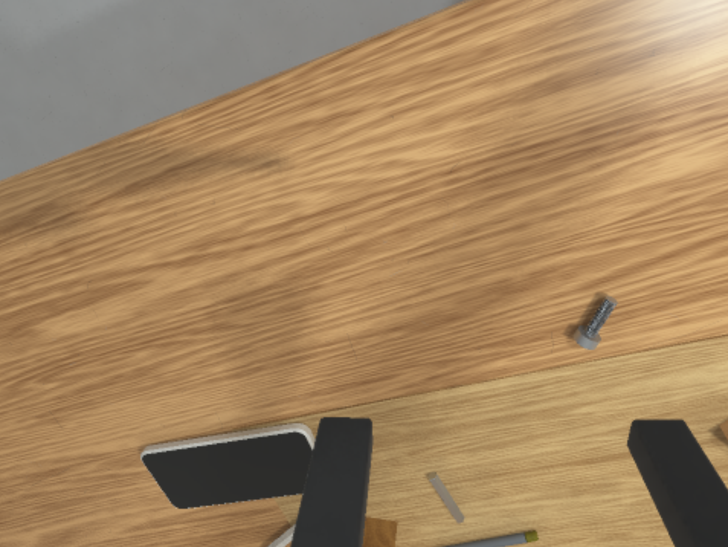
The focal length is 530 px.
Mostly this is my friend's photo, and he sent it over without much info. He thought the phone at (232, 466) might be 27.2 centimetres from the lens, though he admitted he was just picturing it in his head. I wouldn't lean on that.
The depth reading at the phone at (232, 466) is 42.3 centimetres.
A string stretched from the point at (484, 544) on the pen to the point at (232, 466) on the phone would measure 21.1 centimetres.
